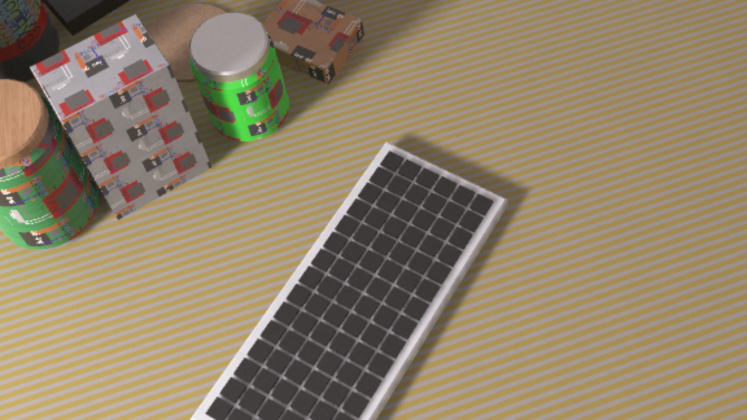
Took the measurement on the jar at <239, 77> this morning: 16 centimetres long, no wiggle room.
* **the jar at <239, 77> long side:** 16 centimetres
